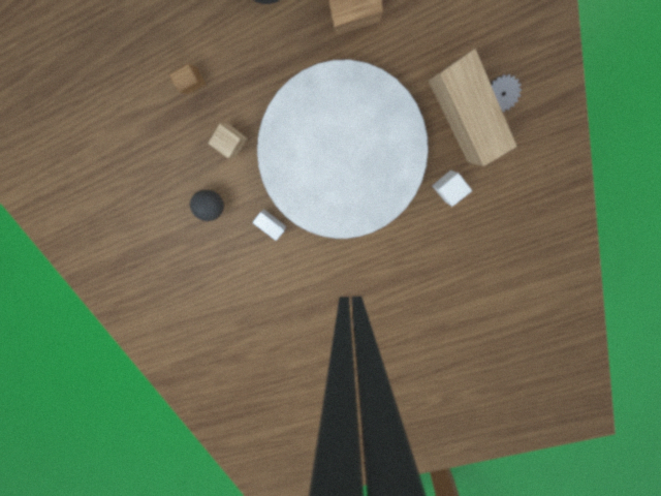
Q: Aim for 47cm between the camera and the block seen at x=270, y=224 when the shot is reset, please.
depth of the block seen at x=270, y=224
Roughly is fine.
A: 41cm
